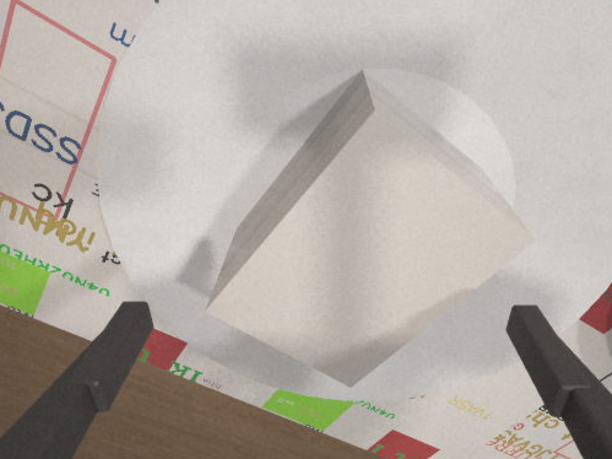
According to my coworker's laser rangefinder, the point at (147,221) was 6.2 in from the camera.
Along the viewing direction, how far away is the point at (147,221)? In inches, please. 6.2 in
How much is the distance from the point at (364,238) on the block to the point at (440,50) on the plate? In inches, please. 2.6 in
